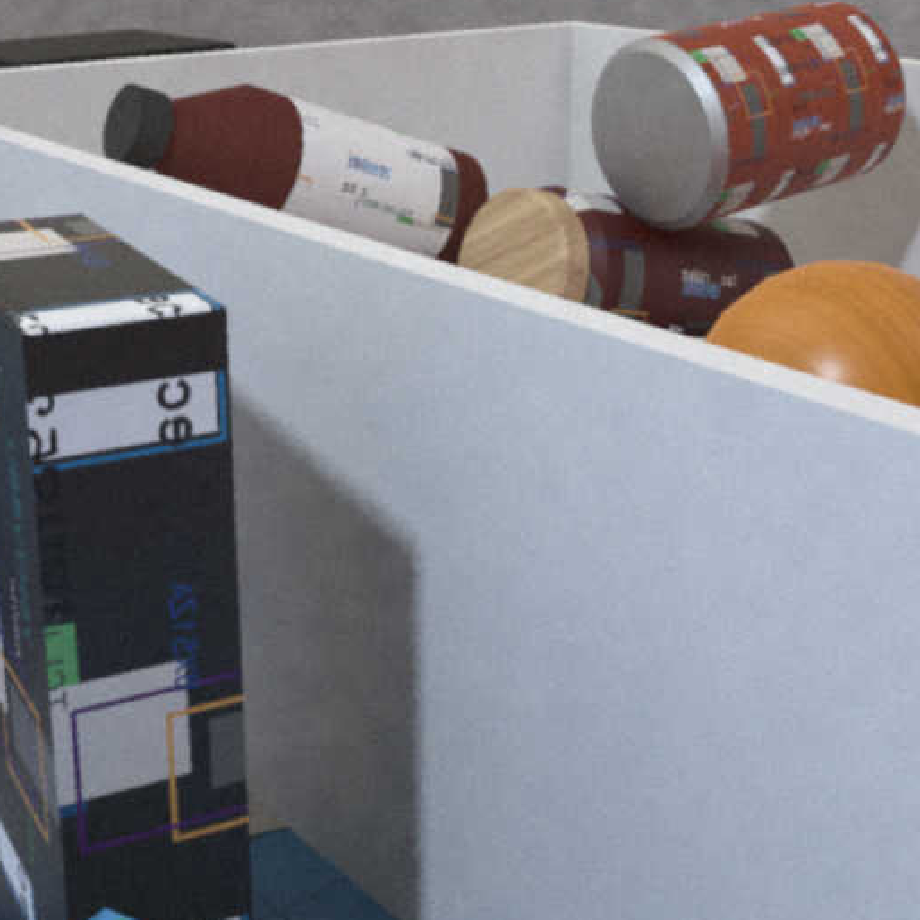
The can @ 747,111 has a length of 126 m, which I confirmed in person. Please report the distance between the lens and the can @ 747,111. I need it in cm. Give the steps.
126 m can't be right, so I'll go by the picture.
Physical span ≈ 12.6 cm
Opposite edges: (594, 150), (902, 73)
Apparent span = √((902 - 594)² + (150 - 73)²) = 317 px
Focal length ≈ 1680 px
Distance from the camera = focal length × physical span / apparent span = 1680 × 12.6 / 317 = 66.8 cm
